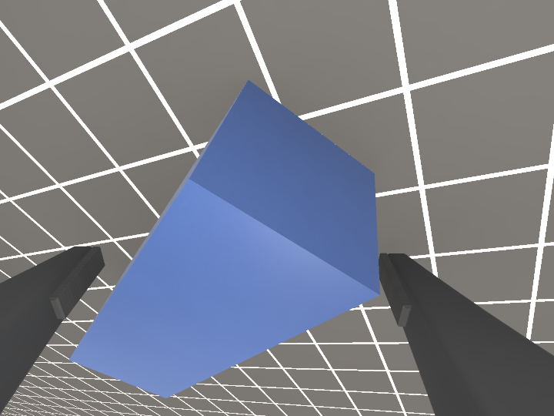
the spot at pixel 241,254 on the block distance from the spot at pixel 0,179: 10.1 cm.
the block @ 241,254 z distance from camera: 5.6 cm.
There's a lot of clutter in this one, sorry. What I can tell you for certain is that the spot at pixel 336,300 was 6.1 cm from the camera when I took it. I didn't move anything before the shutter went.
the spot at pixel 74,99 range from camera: 8.4 cm.
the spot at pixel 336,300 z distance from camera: 6.1 cm.
